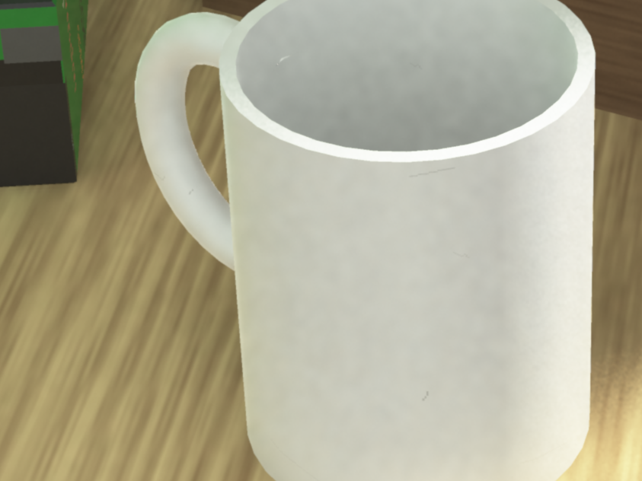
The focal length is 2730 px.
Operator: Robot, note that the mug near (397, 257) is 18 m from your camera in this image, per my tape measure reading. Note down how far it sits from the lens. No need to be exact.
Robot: 18 m can't be right. It looks like about 18 in.
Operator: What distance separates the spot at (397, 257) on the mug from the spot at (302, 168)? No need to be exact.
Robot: 1 in.
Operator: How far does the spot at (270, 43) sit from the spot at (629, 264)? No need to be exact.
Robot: 4 in.
